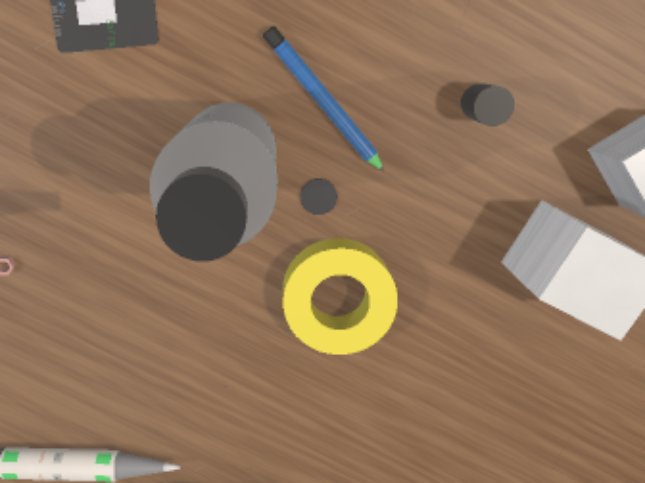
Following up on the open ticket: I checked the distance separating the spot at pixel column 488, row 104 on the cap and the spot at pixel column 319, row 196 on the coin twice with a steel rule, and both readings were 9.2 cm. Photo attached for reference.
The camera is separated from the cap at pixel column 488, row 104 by 31.5 cm.
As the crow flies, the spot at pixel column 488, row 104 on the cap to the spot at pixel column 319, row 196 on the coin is 9.2 cm.
